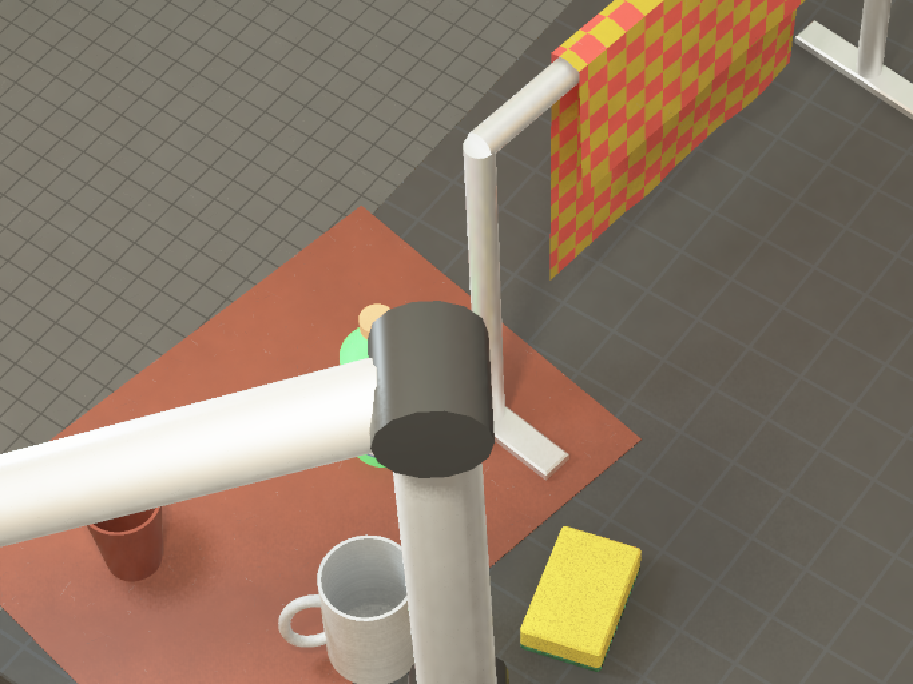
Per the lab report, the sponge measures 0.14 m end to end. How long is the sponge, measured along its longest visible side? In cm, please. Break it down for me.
Actual size = 14.0 cm (from the question)
There's nothing to calculate: the length is 14.0 cm.
